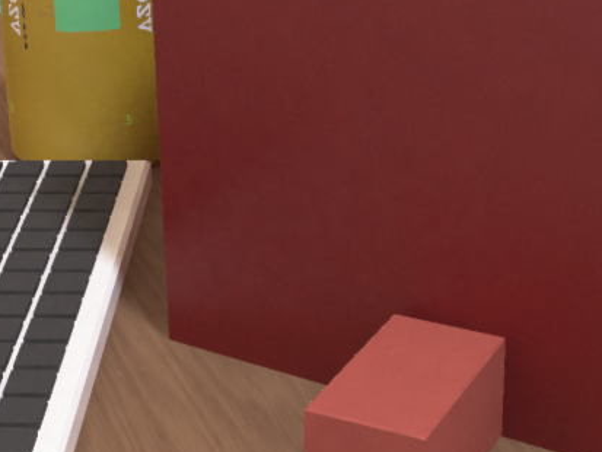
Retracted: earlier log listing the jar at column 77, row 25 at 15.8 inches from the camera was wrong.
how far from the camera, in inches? 28.8
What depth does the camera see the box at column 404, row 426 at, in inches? 19.6
